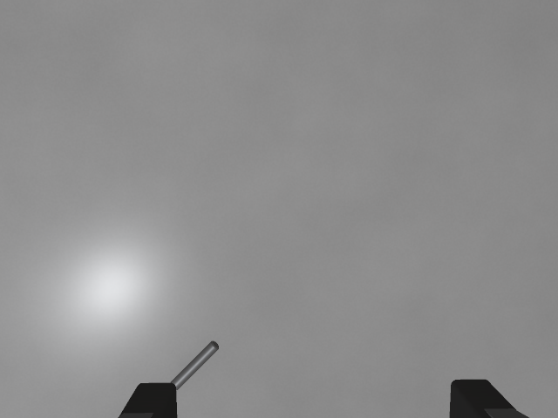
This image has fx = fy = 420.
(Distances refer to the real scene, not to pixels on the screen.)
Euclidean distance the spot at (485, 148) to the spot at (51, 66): 0.161 m
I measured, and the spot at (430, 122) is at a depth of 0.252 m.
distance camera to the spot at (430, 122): 0.252 m
